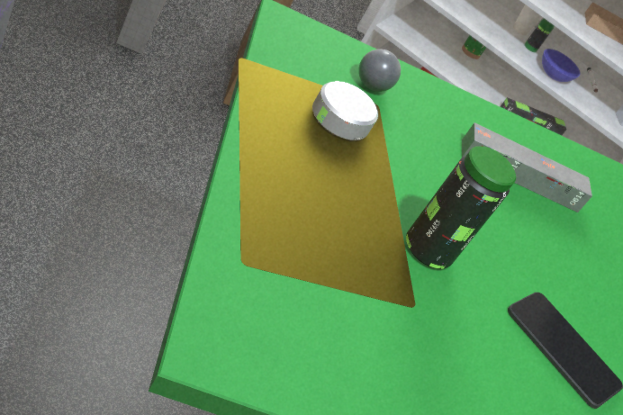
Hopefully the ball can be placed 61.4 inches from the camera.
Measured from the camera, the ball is 51.9 inches away.
